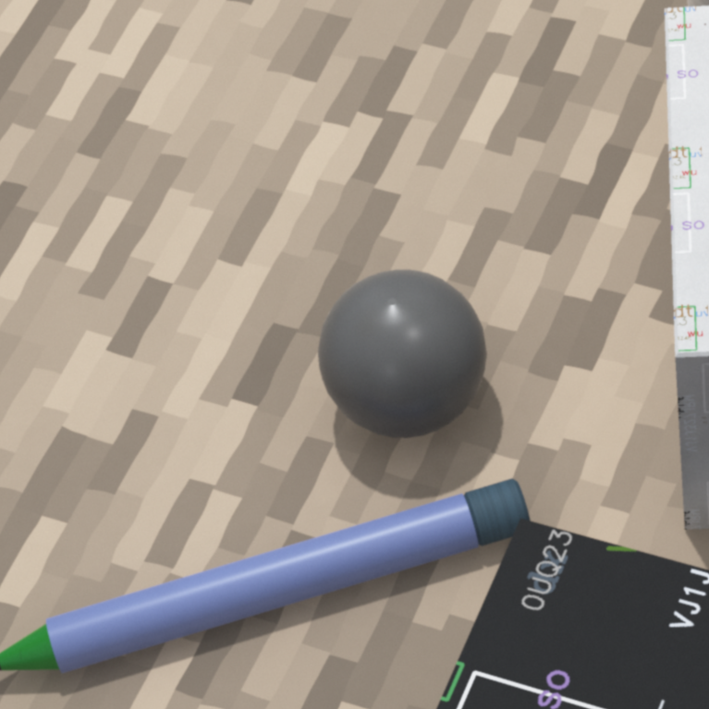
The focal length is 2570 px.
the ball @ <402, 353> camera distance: 67 cm
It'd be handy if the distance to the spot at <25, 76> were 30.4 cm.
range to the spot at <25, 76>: 80.6 cm
